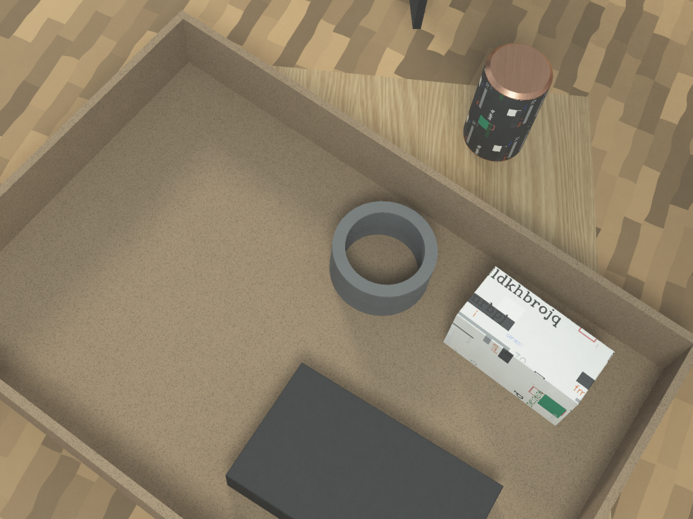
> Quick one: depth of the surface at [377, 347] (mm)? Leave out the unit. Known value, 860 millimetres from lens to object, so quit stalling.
860
